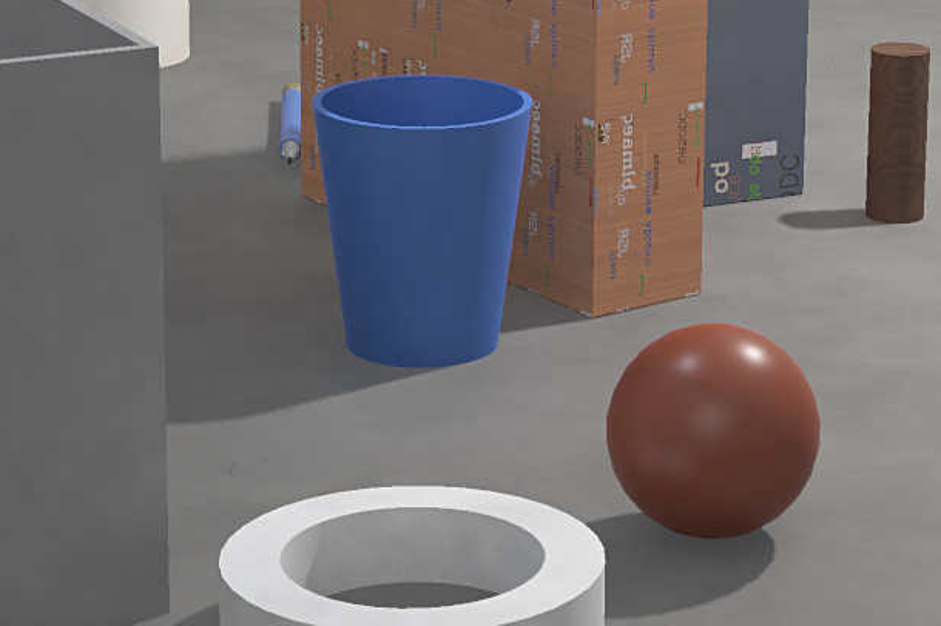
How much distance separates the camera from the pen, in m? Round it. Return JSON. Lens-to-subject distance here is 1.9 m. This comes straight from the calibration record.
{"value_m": 1.9}
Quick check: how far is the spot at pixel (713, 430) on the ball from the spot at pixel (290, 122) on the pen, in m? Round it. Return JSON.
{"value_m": 0.68}
